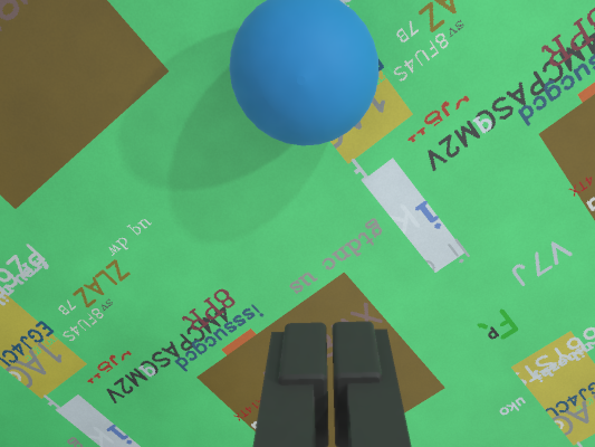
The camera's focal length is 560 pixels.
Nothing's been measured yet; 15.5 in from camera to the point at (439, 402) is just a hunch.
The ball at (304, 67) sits 6.4 in from the camera.
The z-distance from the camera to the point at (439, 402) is 10.3 in.
